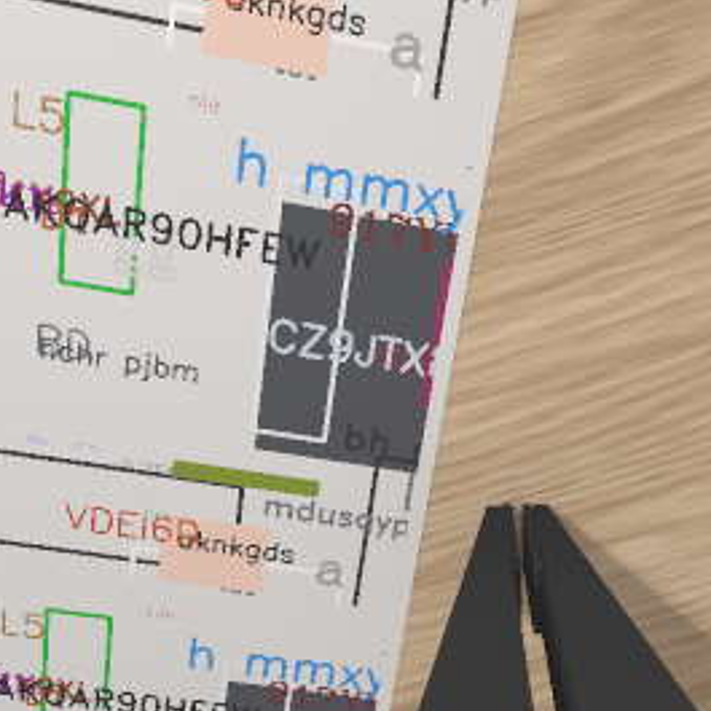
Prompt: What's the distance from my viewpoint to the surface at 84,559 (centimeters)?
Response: 15.3

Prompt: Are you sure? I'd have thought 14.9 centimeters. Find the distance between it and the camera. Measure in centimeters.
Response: 15.3

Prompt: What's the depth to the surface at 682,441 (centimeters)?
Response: 13.5

